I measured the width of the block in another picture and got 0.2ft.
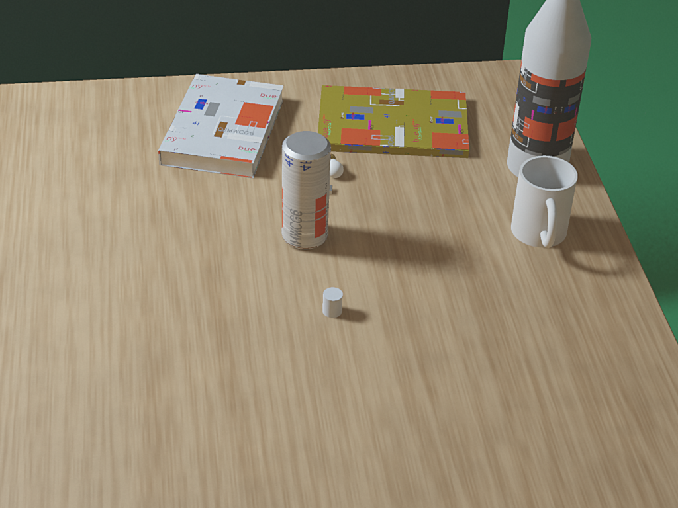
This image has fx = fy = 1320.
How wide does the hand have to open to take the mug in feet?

0.2ft

